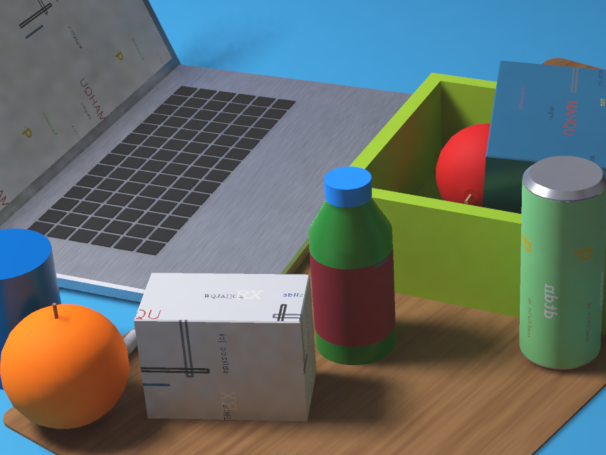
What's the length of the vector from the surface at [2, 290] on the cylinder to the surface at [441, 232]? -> ~29.3cm
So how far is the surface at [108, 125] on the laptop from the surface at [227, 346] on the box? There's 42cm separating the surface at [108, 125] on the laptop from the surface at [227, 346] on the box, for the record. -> 42cm
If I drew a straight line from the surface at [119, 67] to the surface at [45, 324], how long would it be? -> ~44cm
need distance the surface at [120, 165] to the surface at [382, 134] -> ~23.9cm
